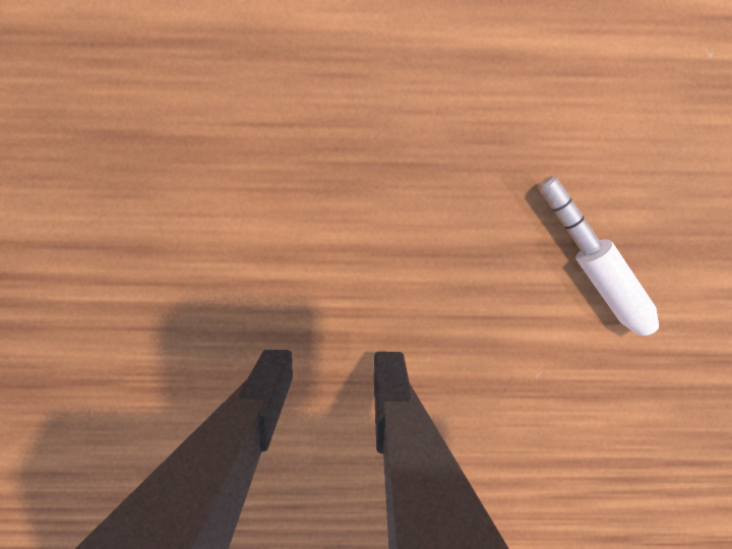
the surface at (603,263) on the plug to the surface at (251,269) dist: 11.9 cm
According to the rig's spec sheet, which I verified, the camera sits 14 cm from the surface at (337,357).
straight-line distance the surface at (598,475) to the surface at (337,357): 12.2 cm
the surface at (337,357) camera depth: 14 cm
